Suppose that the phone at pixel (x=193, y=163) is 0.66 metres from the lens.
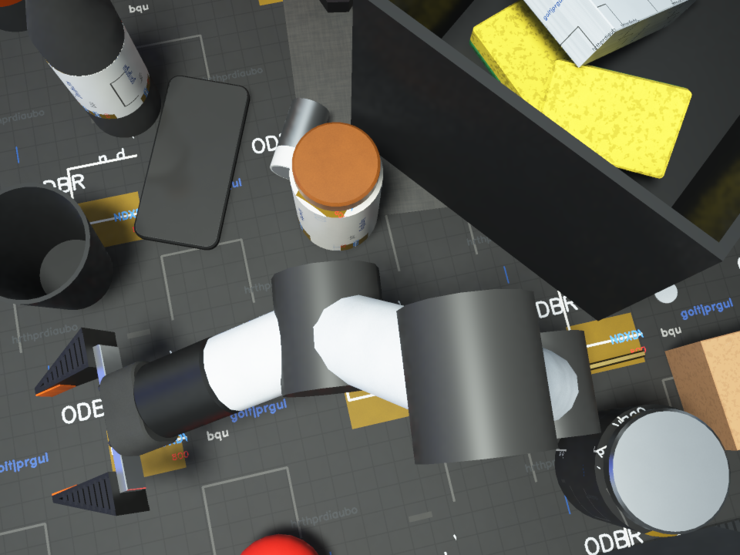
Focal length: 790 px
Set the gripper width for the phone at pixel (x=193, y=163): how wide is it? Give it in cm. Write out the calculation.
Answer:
Distance from the camera = 66.0 cm, as given
Endpoints: (151, 153), (234, 171)
Size in pixels = sqrt((234 - 151)^2 + (171 - 153)^2) = 85 px
Physical size = distance from the camera * size in pixels / focal length = 66.0 * 85 / 790 = 7.1 cm
